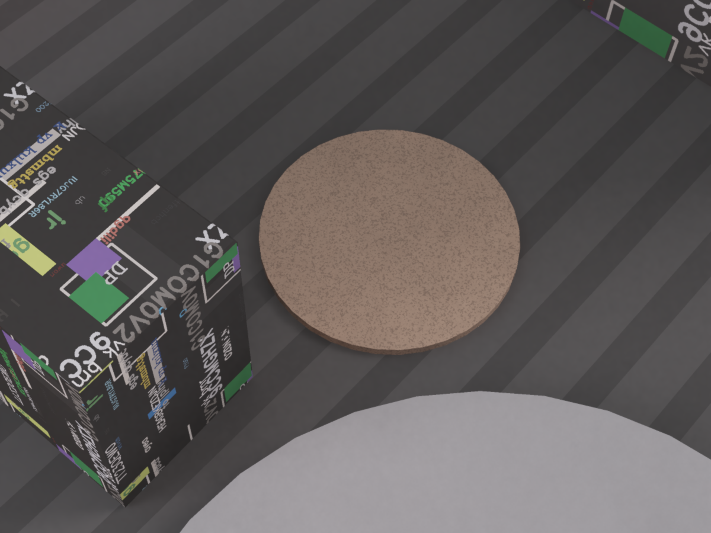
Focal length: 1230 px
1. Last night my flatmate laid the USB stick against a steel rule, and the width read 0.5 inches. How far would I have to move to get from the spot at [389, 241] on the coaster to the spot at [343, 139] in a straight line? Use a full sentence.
Measured in 3D, the distance from the spot at [389, 241] on the coaster to the spot at [343, 139] is 2.1 inches.
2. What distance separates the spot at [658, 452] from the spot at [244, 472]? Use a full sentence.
The 3D distance between the spot at [658, 452] and the spot at [244, 472] comes to 5.6 inches.
